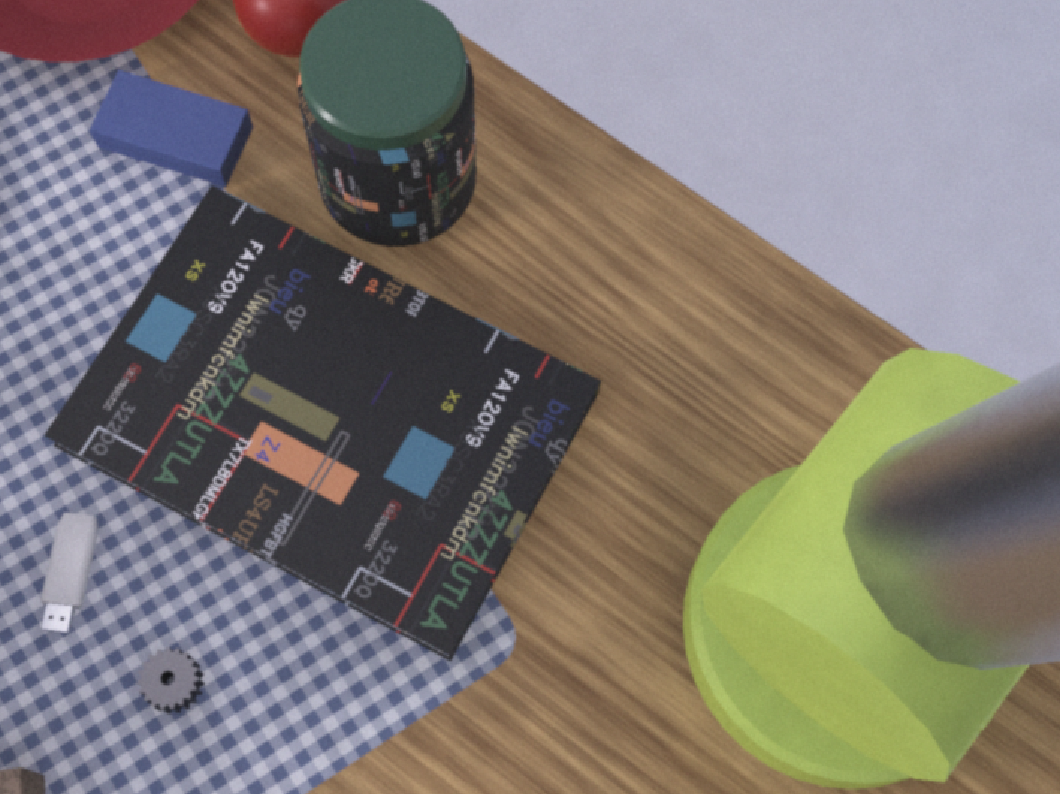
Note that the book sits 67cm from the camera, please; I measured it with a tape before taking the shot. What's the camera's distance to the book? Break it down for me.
Depth ~ 67.0 cm (your figure)
Answer: 67.0 cm
